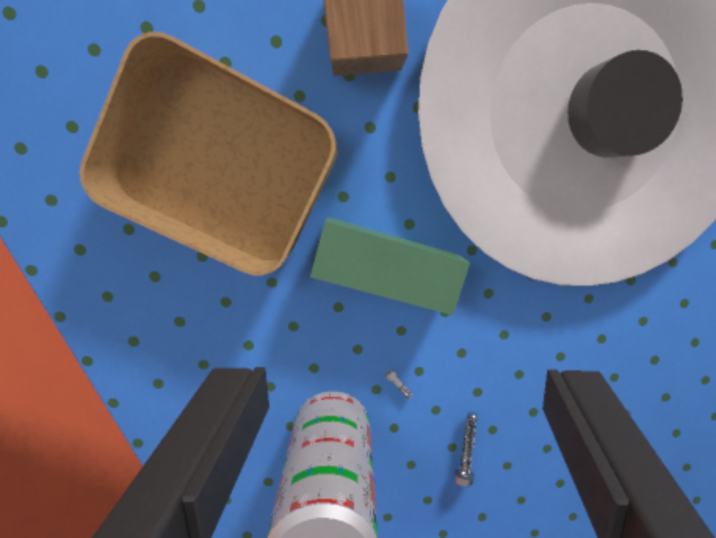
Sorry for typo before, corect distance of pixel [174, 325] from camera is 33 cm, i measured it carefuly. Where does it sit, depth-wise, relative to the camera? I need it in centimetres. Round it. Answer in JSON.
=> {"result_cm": 33}
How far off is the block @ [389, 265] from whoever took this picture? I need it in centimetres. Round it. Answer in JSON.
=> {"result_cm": 29}
